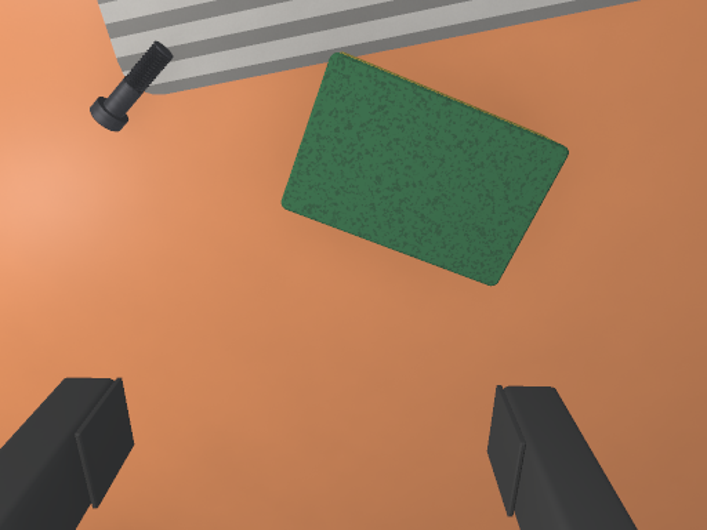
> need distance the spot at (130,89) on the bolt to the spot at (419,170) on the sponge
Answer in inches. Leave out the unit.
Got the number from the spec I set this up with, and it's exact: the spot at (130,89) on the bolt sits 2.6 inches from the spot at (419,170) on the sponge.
2.6
